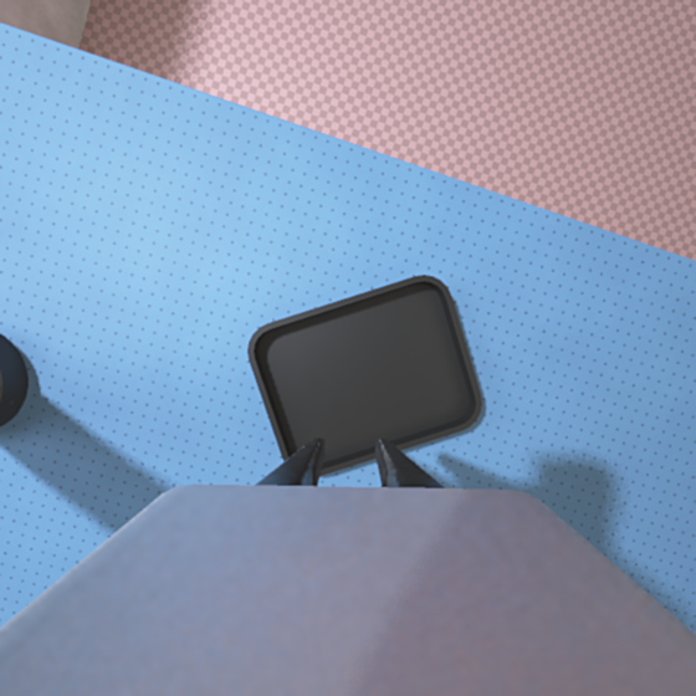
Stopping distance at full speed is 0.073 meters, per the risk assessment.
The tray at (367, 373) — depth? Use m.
about 0.223 meters
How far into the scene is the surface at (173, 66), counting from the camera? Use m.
about 0.793 meters
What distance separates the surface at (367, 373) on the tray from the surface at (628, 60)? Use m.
about 1.347 meters
